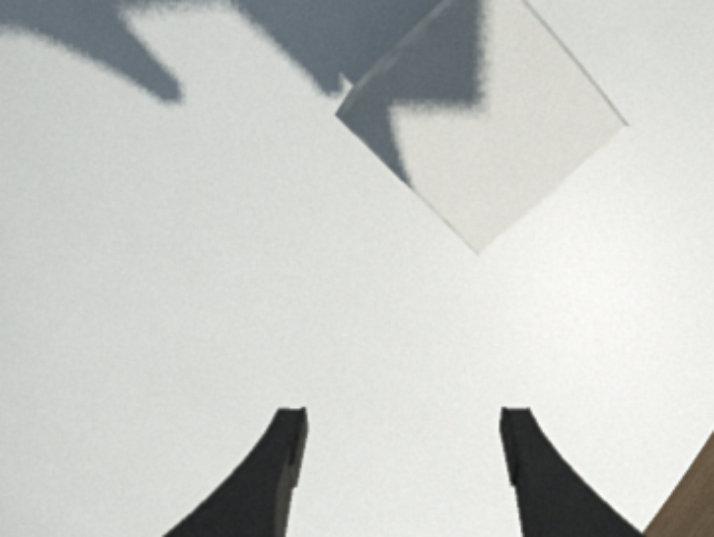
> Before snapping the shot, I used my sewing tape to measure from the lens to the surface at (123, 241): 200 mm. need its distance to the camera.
200 mm
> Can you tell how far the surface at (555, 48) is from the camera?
approx. 116 mm
